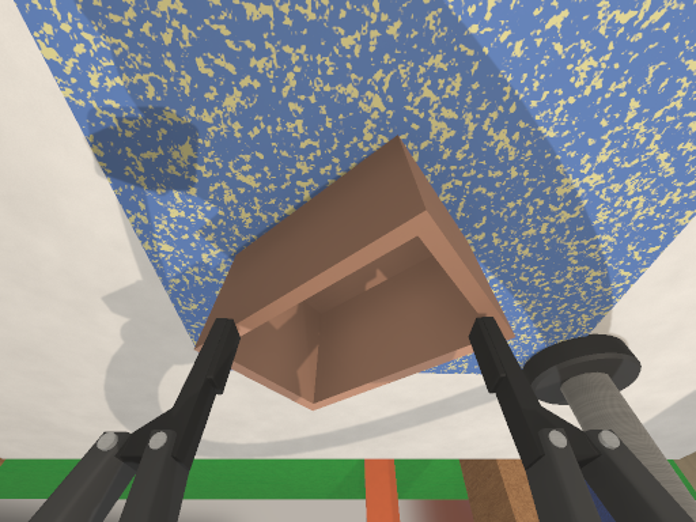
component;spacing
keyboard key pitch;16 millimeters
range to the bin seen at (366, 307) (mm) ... 207
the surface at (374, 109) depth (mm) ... 144
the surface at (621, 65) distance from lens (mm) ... 132
